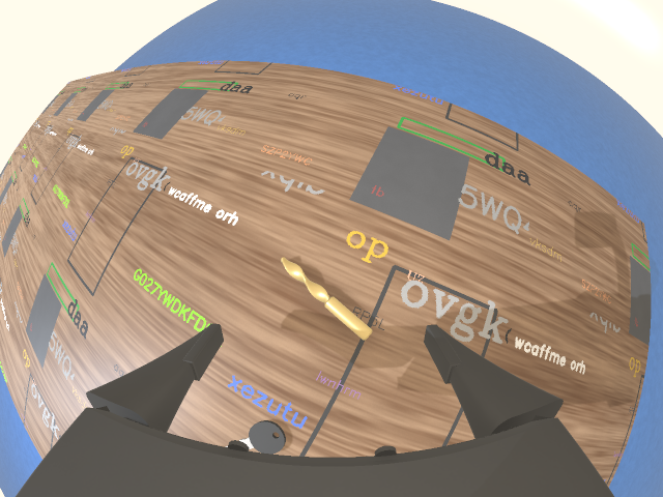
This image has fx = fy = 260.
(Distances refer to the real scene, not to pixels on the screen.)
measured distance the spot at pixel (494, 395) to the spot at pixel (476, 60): 2.659 metres
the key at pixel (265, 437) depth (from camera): 0.118 metres
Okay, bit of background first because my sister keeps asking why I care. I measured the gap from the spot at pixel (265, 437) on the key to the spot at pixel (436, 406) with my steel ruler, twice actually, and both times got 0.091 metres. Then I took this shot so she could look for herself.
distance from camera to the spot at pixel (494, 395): 0.06 metres
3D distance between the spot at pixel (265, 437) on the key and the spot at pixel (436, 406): 0.091 metres
